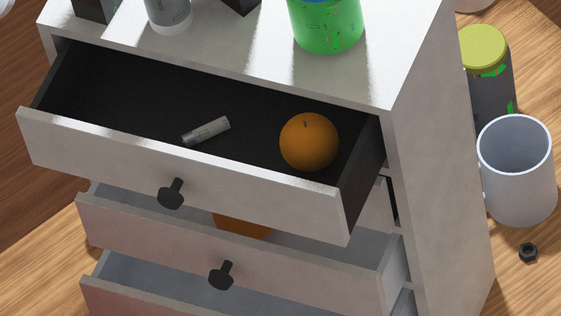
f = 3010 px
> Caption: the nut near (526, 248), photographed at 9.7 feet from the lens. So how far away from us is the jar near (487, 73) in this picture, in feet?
around 9.7 feet
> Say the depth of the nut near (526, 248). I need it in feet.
9.7 feet
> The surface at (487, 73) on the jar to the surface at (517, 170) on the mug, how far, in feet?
around 0.4 feet
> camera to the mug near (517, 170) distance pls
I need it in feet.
around 9.9 feet
